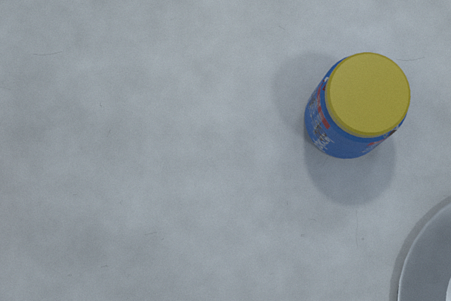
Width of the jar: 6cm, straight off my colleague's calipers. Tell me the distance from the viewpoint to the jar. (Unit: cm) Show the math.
True span = 6.0 cm, as given
Edges: (322, 78), (393, 133)
Span in pixels = sqrt((393 - 322)**2 + (133 - 78)**2) = 90 px
Focal length ~ 1190 px
Depth = focal length * true span / span in pixels = 1190 * 6.0 / 90 = 79.3 cm
